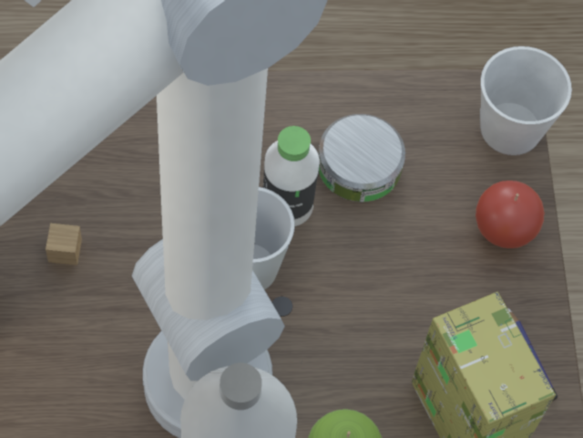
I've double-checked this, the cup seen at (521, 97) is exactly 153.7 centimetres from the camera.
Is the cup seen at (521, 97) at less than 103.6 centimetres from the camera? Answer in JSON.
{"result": false}

